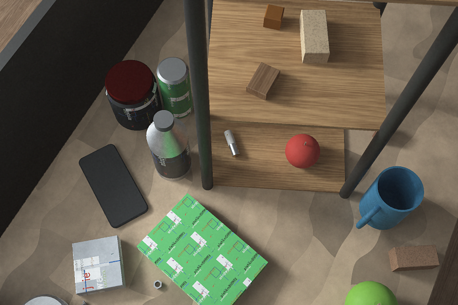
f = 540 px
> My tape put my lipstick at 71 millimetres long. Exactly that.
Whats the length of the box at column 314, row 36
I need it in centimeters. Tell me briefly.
around 7.4 cm
